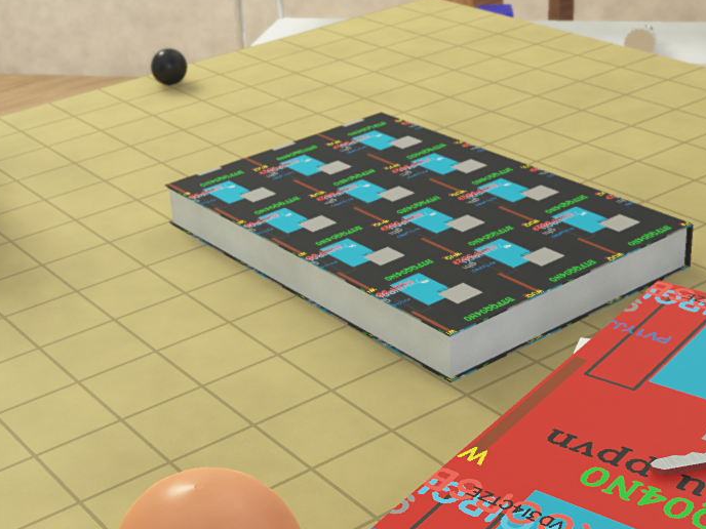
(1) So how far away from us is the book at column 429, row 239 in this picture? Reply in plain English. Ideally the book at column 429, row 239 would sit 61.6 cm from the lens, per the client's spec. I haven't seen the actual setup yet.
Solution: Maybe 67.2 cm.
